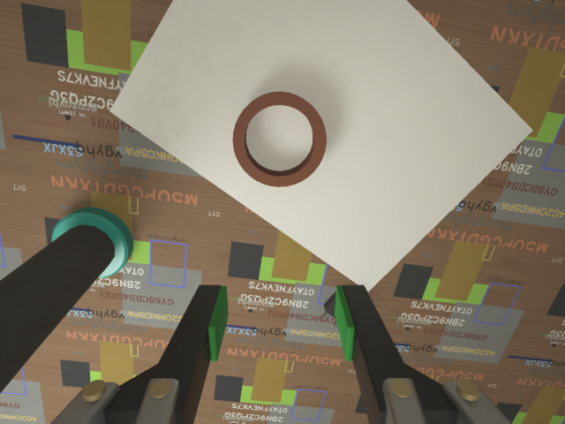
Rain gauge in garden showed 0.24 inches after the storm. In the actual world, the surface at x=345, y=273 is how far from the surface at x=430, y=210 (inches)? 5 inches.
